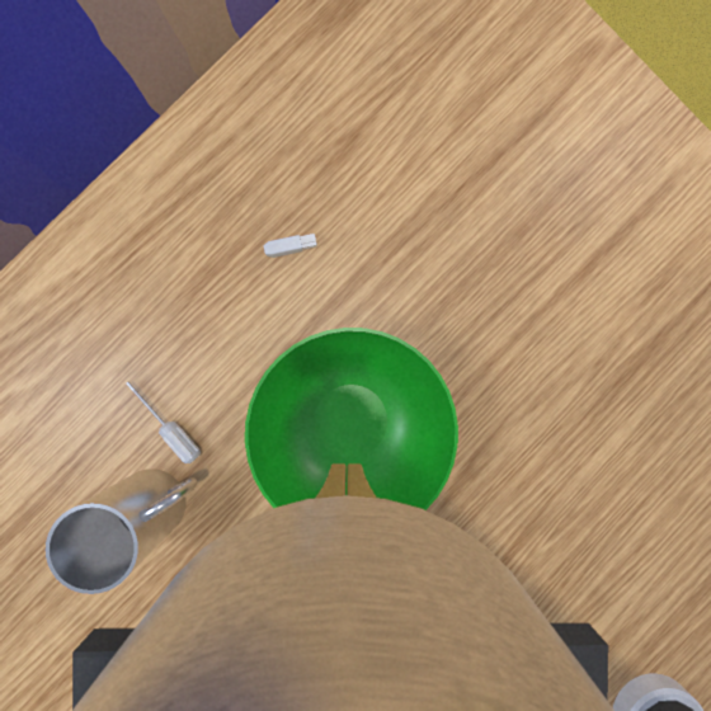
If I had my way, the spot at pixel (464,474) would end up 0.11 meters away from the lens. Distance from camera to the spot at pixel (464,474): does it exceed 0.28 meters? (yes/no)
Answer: Yes
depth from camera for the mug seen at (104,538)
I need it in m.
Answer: Its depth is about 0.33 meters.
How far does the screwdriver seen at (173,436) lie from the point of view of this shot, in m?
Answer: Maybe 0.35 meters.
